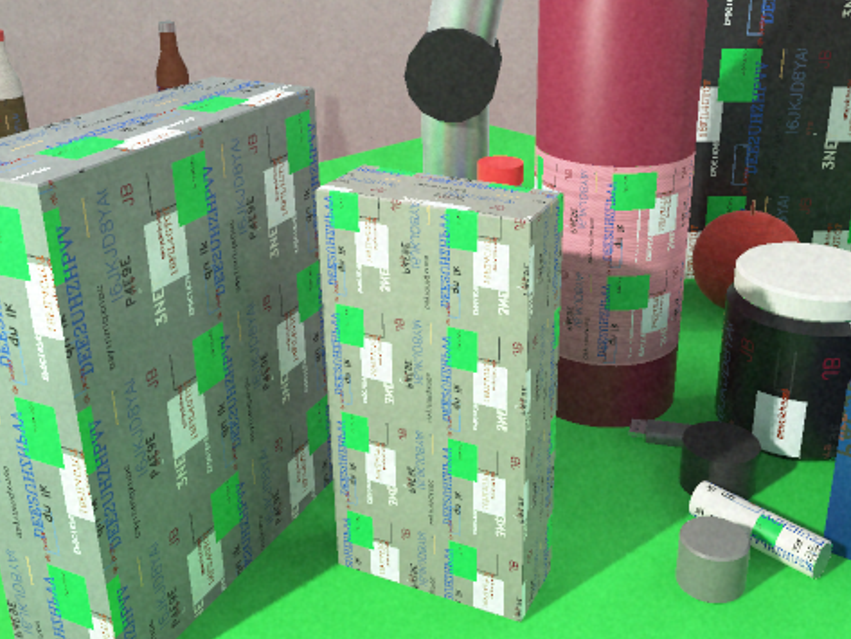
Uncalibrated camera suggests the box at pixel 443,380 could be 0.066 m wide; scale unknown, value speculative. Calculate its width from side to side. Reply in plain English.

The width across the box at pixel 443,380 works out to 0.096 m.

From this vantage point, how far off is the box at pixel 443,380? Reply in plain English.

Relative to the camera, the box at pixel 443,380 sits at a depth of 0.387 m.

